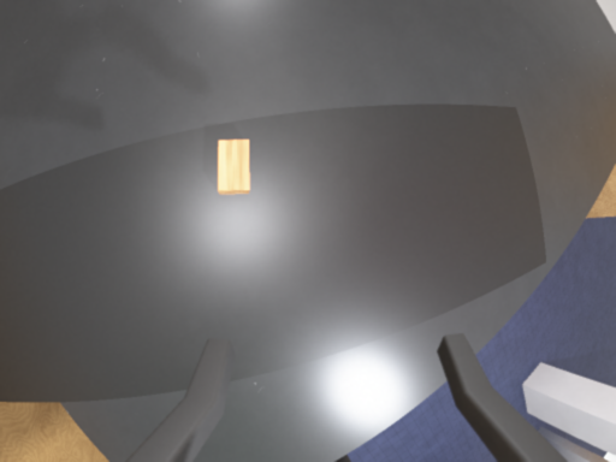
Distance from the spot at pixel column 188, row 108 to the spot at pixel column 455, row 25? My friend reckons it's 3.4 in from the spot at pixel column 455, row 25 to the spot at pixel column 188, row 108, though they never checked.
13 in

